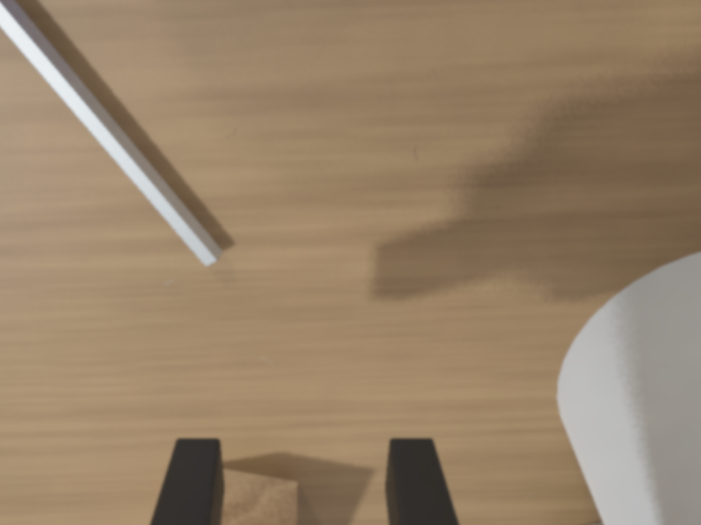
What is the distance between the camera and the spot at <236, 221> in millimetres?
159
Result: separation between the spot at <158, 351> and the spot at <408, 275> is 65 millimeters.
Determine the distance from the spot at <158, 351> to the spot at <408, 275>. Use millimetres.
65
